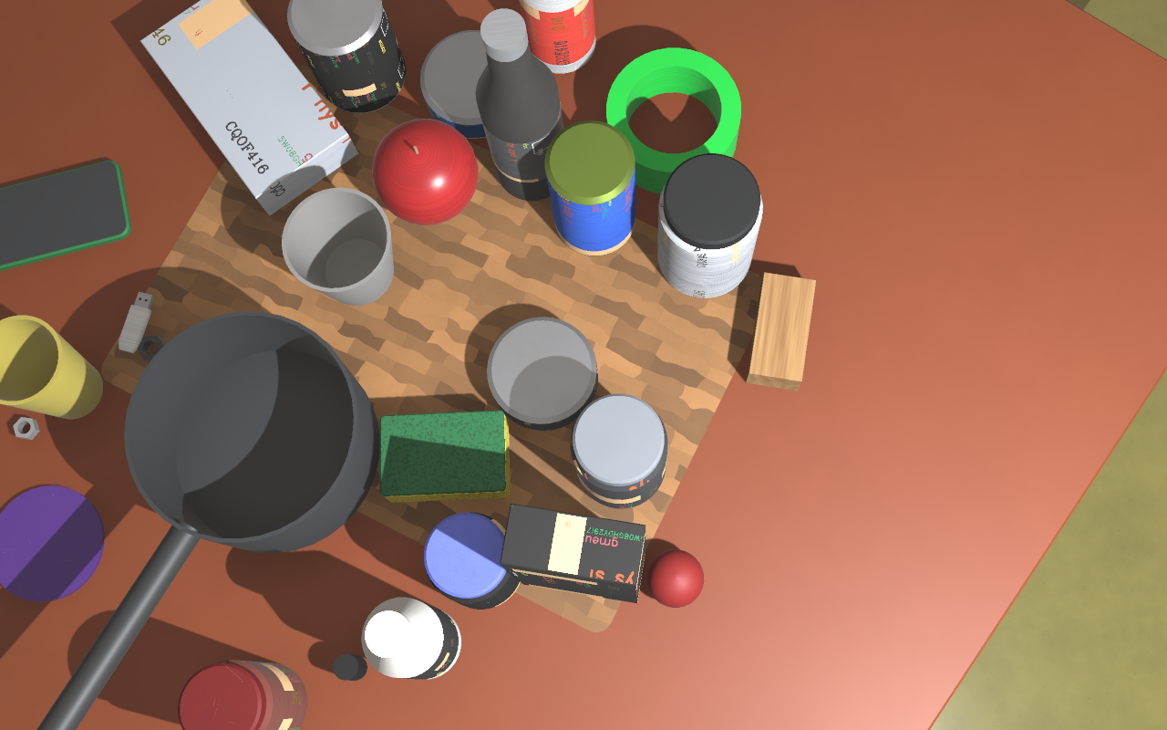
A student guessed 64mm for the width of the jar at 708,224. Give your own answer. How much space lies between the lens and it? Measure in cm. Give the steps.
True span ≈ 7.2 cm
Endpoints: (658, 217), (757, 233)
Span in the image = √((757 - 658)² + (233 - 217)²) = 100 px
Focal length ≈ 1300 px
Distance from the camera = focal length · true span / span in the image = 1300 · 7.2 / 100 = 93.6 cm
